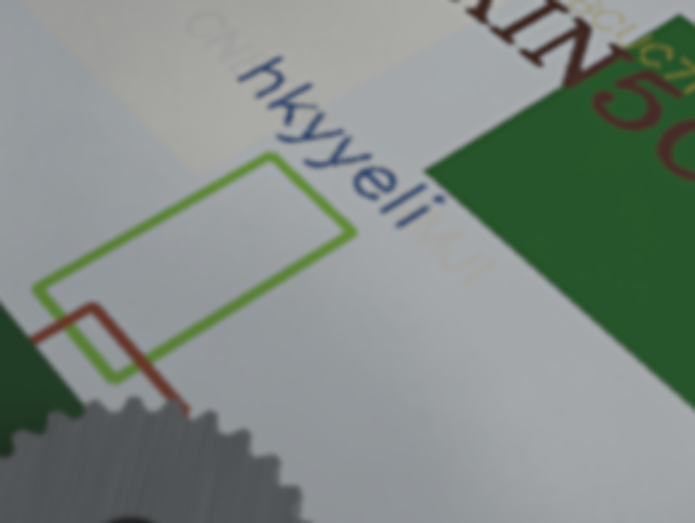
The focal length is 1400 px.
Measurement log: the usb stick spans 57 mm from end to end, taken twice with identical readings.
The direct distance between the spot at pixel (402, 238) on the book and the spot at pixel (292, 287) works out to 14 mm.
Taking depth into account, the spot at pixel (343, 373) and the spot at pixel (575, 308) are 27 mm apart.
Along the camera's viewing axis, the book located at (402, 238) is 157 mm out.
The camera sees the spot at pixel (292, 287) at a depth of 152 mm.
